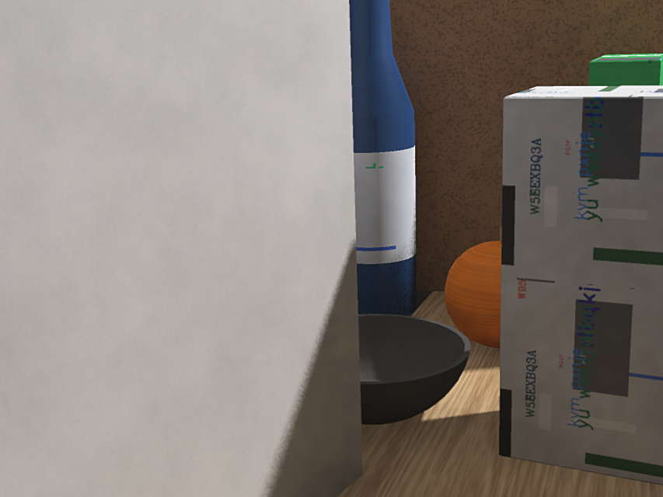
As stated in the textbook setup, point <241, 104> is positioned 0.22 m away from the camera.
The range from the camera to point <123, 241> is 0.192 m.
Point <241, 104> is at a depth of 0.22 m.
